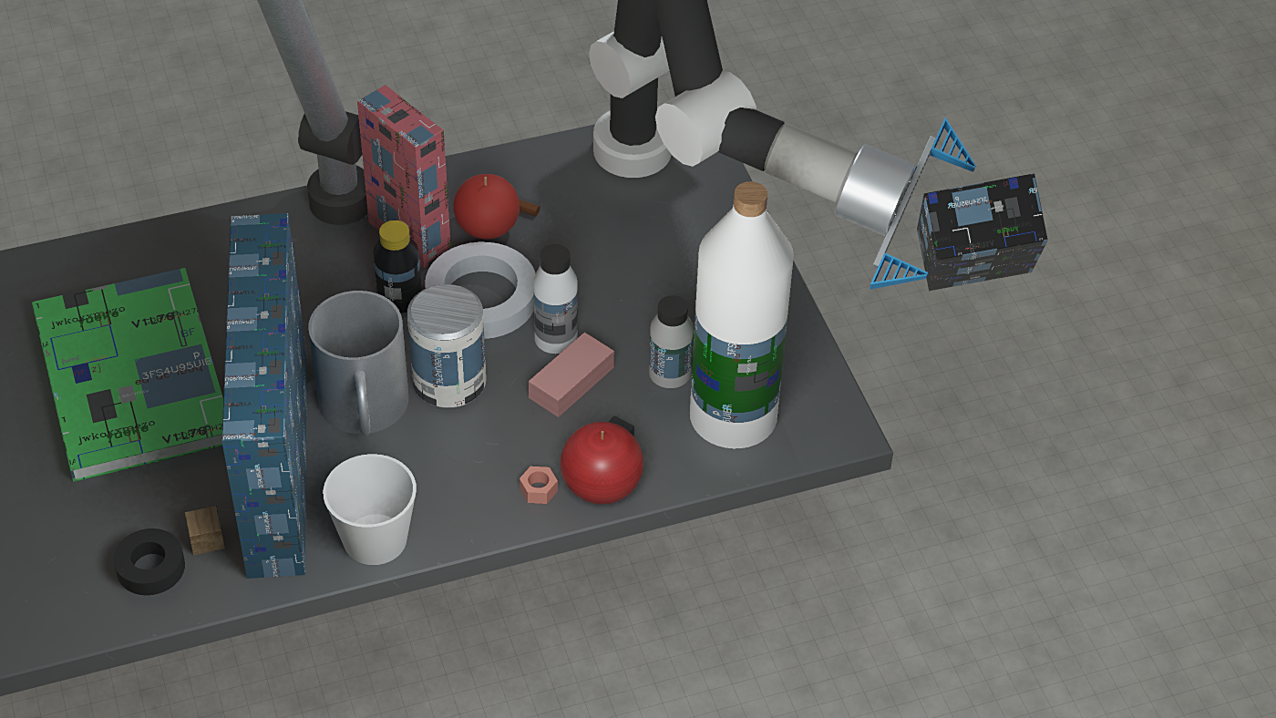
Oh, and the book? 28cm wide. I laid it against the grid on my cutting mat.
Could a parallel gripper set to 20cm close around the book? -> No
